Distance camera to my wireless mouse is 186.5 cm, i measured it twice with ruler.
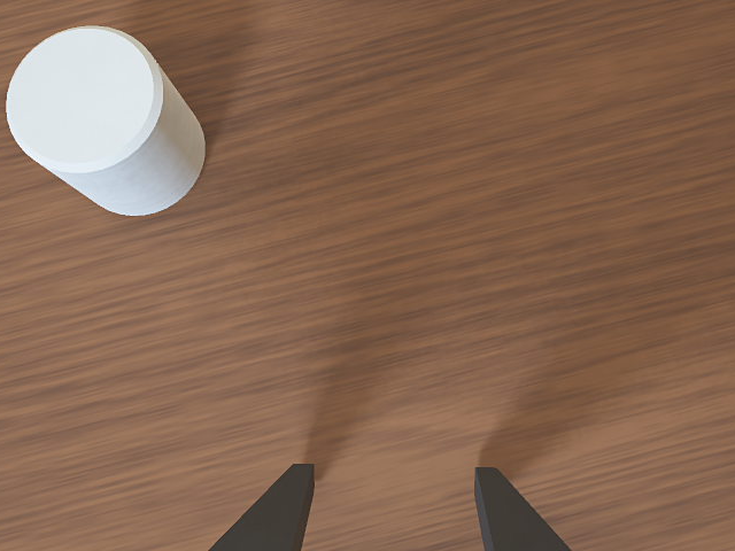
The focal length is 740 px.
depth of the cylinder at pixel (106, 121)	12.3 cm.
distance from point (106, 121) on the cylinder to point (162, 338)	4.3 cm.
